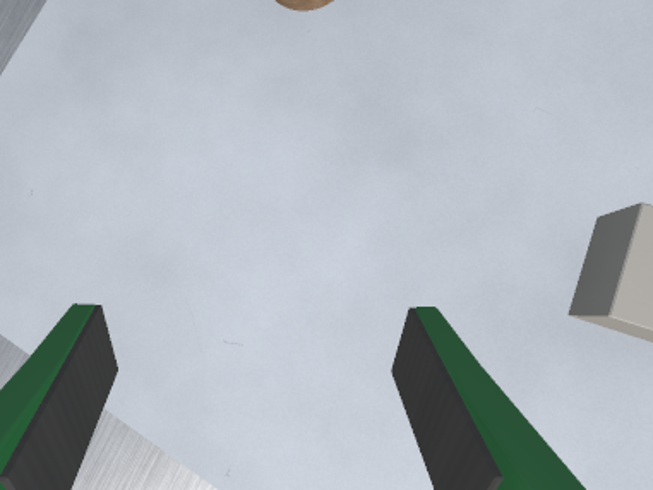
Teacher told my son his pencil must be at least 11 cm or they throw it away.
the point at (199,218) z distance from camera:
12.7 cm
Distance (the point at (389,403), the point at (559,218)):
7.5 cm
